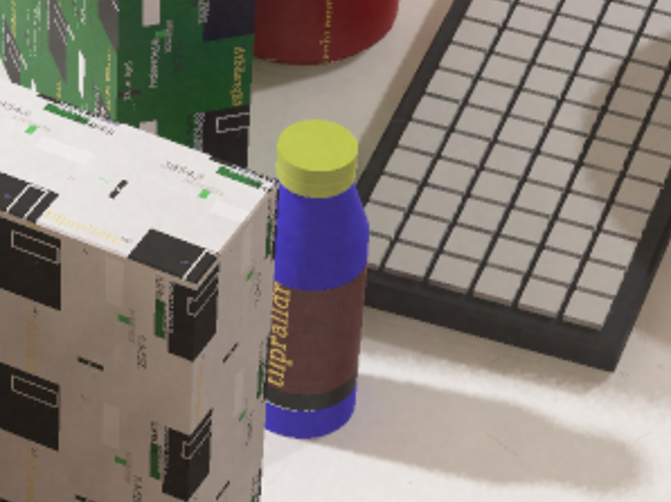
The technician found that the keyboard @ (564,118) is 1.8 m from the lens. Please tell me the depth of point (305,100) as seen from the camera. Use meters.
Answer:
Approx. 1.83 m.
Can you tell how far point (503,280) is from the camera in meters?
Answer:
Approx. 1.71 m.
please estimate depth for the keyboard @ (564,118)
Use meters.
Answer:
1.8 m.
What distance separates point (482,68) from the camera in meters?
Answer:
Approx. 1.83 m.
